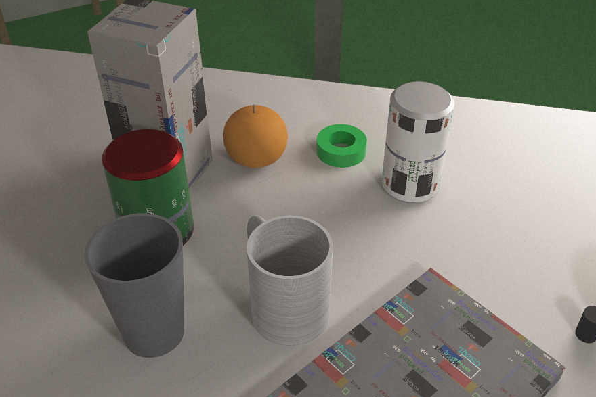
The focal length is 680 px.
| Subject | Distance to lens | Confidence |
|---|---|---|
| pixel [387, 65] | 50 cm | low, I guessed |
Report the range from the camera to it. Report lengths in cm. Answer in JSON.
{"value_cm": 246.3}
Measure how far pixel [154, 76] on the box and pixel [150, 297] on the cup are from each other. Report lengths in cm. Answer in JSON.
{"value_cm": 21.9}
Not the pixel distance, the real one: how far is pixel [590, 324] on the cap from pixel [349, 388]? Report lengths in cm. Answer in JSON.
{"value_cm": 22.6}
